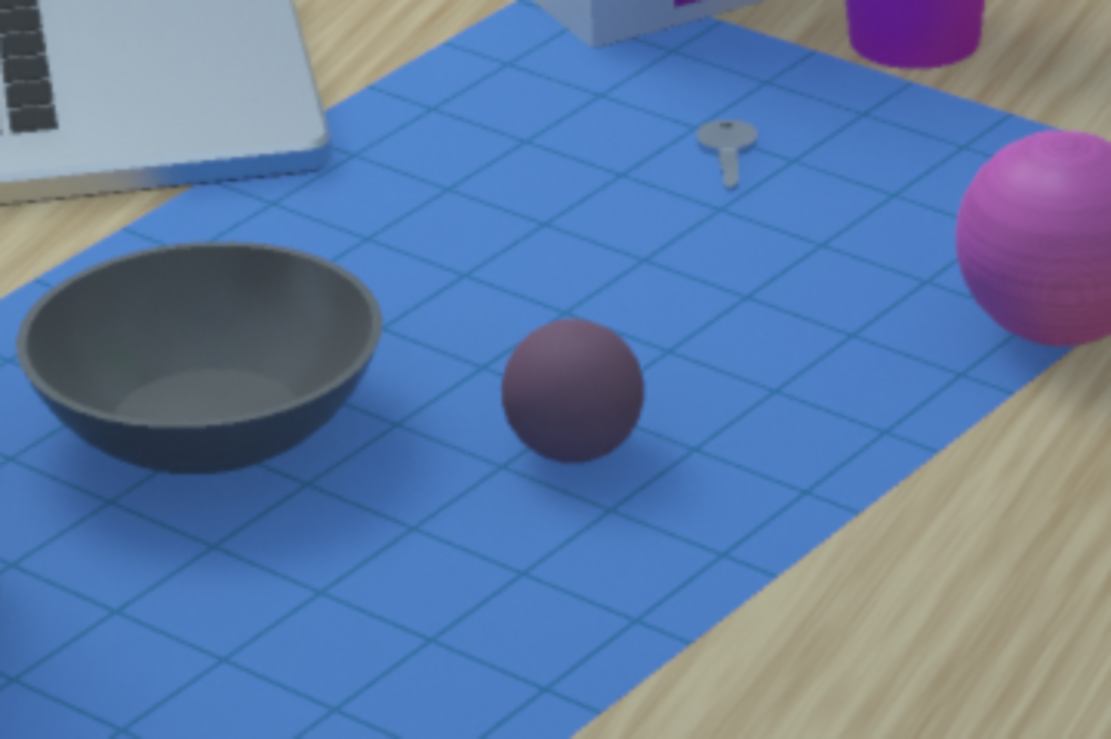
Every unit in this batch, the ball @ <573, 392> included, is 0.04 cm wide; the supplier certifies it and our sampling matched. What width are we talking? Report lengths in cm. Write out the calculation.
0.04 cm can't be right, so I'll go by the picture.
Distance from the camera ≈ 135.2 cm
Opposite edges: (503, 392), (644, 392)
Size in pixels = 644 − 503 = 141 px
Focal length ≈ 4590 px
True size = distance from the camera × size in pixels / focal length = 135.2 × 141 / 4590 = 4.2 cm
